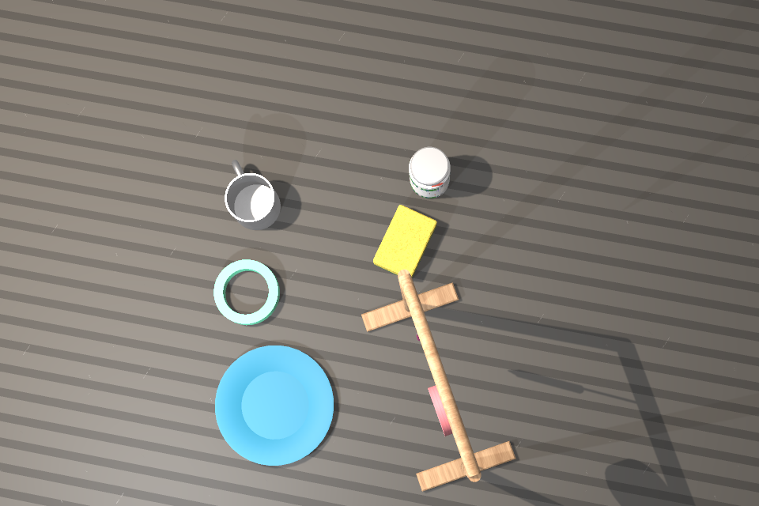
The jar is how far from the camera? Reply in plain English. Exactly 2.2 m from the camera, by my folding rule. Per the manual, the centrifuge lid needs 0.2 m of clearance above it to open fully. It's 2.2 m.
